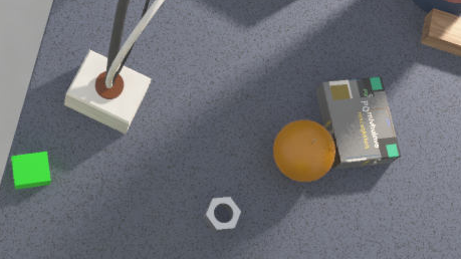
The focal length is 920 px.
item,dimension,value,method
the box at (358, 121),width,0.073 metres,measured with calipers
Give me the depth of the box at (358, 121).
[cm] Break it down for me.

True size = 7.3 cm (from the question)
Endpoints: (326, 129), (390, 115)
Size in the image = sqrt((390 - 326)^2 + (129 - 115)^2) = 66 px
Distance from the camera = focal length * true size / size in the image = 920 * 7.3 / 66 = 101.8 cm
